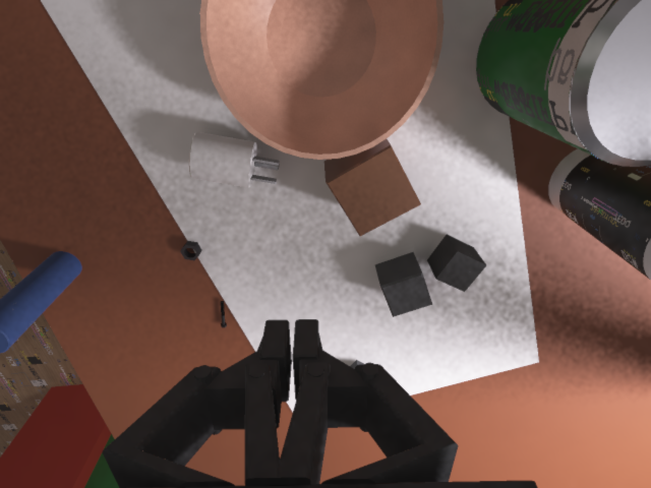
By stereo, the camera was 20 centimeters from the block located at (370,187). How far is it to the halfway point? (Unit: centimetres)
10 centimeters.

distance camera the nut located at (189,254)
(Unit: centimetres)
25.7 centimeters.

